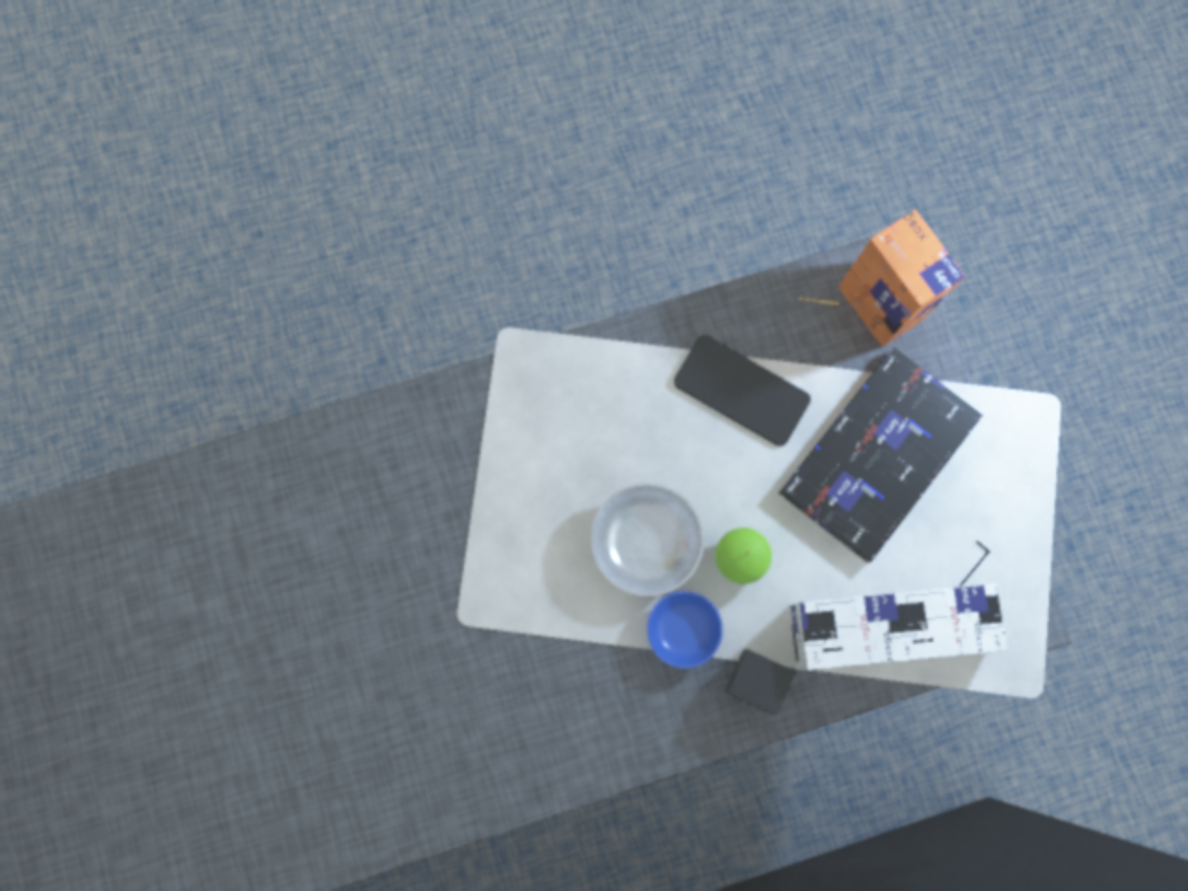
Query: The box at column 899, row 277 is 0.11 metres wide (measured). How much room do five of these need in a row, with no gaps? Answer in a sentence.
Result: Going by the figure you gave, it's 0.55 metres.
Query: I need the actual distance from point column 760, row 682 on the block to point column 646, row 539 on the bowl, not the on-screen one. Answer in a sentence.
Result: It comes to 0.22 metres.
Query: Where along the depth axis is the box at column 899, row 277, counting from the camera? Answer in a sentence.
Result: The camera is 1.38 metres from the box at column 899, row 277.
